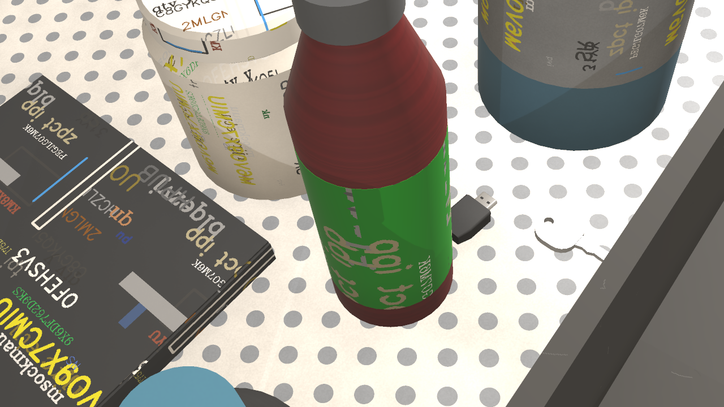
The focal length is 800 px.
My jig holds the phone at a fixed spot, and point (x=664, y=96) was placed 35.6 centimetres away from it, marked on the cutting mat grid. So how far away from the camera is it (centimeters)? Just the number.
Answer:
35.6
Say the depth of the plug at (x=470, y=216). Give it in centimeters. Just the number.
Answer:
33.3
